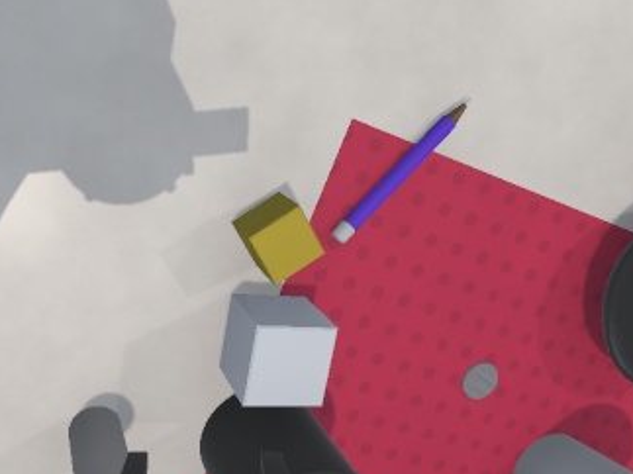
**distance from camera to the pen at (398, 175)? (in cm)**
roughly 37.4 centimetres

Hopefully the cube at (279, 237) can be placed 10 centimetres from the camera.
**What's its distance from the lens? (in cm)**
roughly 33.2 centimetres

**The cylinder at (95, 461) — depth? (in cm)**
roughly 30.9 centimetres

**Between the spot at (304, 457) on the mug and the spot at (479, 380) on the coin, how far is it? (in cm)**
roughly 16.2 centimetres

